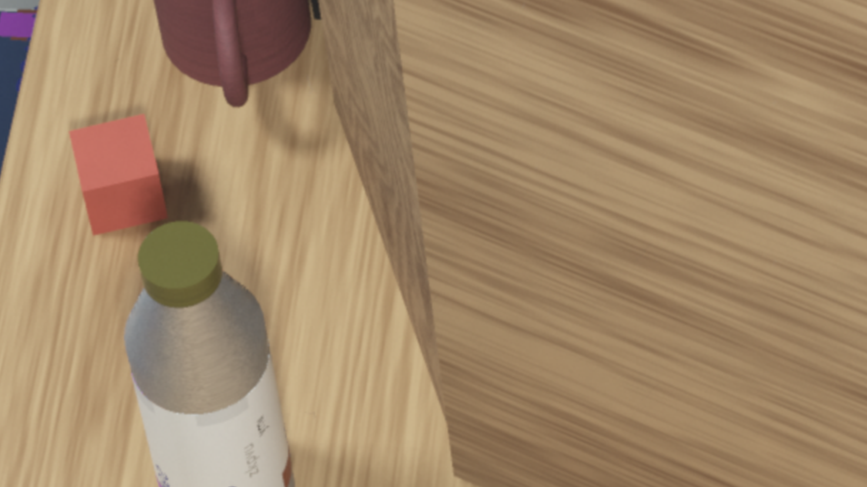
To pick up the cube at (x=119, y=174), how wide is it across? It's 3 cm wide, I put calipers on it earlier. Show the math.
Real size = 3.0 cm (your figure)
So the width is 3.0 cm.
